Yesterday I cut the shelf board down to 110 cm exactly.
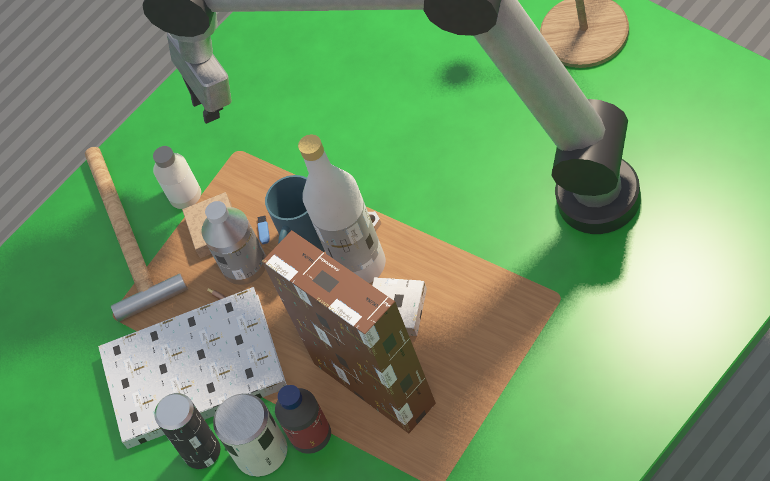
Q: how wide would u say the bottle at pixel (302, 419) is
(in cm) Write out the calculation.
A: Distance ≈ 219.9 cm
Endpoints: (283, 429), (320, 408)
Size in pixels = √((320 - 283)² + (429 - 408)²) = 43 px
Focal length ≈ 1680 px
True size = distance × size in pixels / focal length = 219.9 × 43 / 1680 = 5.6 cm
